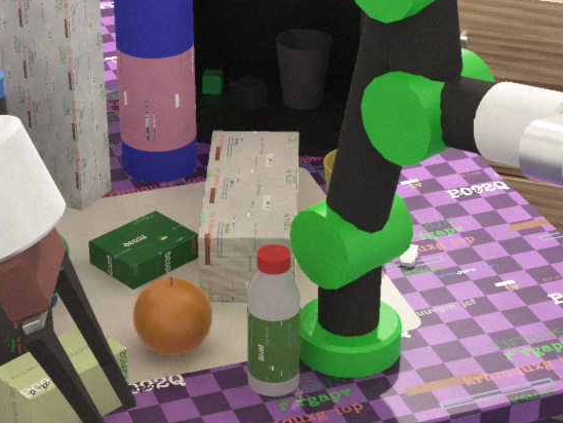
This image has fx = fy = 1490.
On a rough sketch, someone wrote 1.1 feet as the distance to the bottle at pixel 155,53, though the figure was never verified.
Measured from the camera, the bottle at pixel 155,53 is 5.4 feet away.
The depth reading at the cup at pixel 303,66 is 6 feet.
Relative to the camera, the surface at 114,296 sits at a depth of 5 feet.
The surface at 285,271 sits 4.3 feet from the camera.
